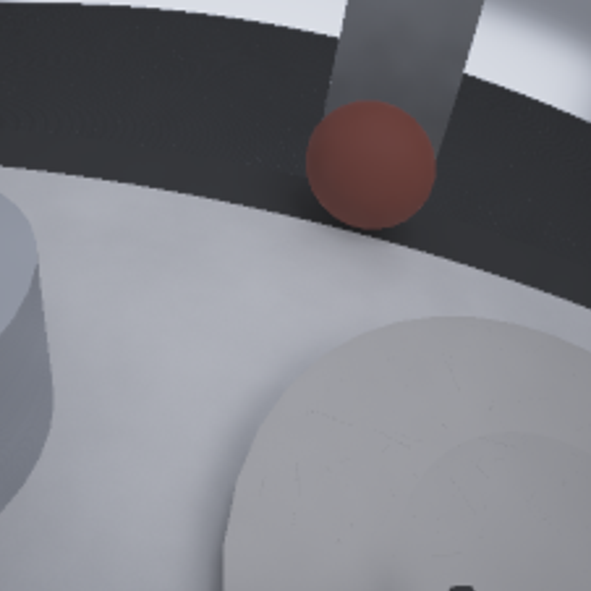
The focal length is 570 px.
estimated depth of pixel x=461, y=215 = 1969 millimeters
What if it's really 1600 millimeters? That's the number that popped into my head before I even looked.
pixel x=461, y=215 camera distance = 1969 millimeters
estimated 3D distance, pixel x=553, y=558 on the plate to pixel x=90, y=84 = 2652 millimeters
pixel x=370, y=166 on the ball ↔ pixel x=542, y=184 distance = 2605 millimeters
